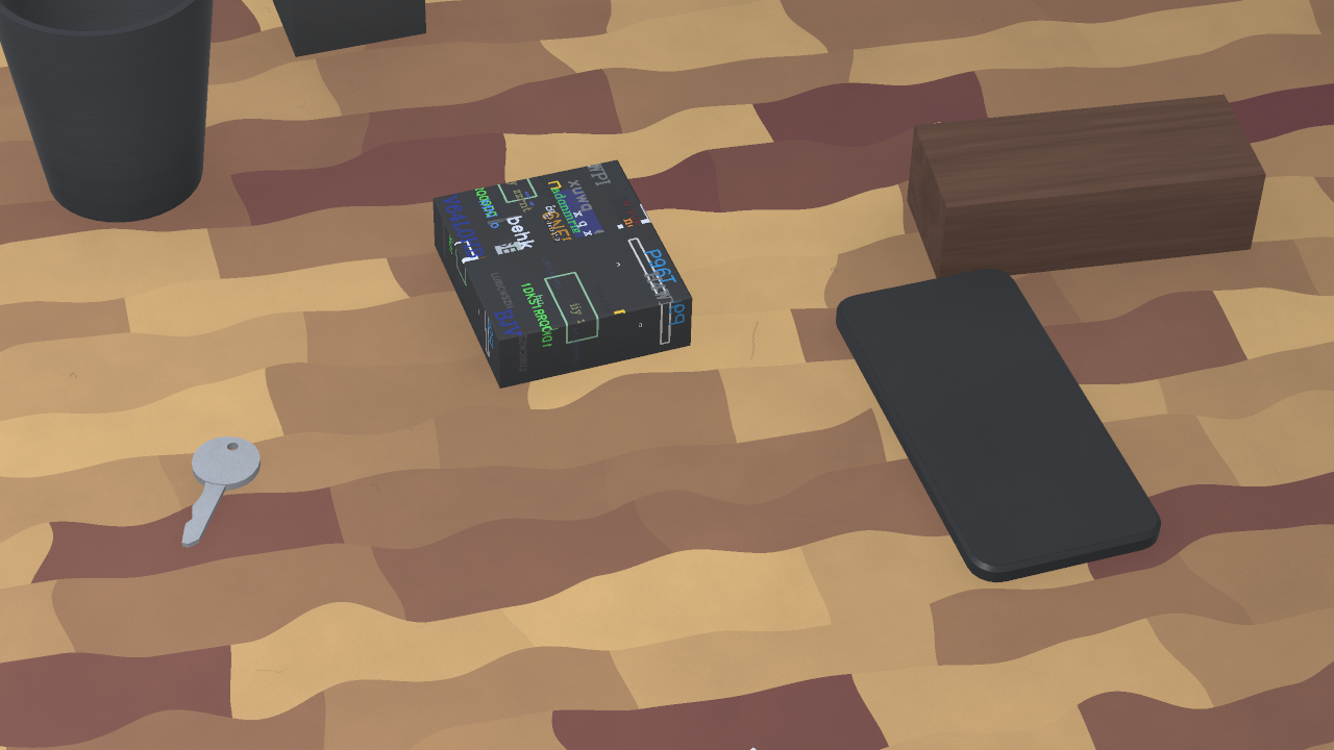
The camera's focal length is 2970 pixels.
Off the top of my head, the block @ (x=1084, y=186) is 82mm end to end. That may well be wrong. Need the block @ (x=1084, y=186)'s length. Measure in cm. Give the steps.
Depth ≈ 113.7 cm
Opposite edges: (908, 205), (1263, 170)
Size in pixels = √((1263 − 908)² + (205 − 170)²) = 357 px
True size = depth × size in pixels / focal length = 113.7 × 357 / 2970 = 13.7 cm
